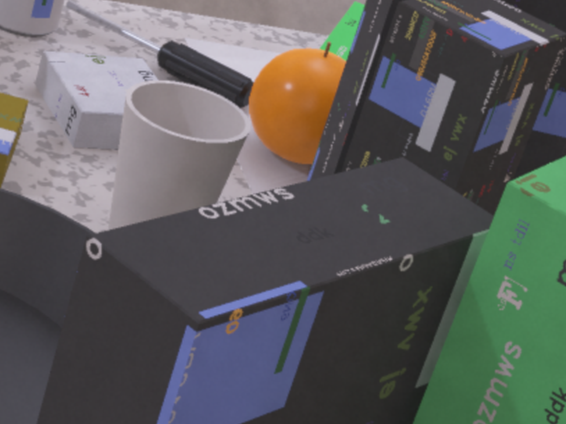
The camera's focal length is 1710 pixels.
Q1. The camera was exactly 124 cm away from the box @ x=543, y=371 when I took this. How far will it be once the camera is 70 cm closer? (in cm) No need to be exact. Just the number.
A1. 54

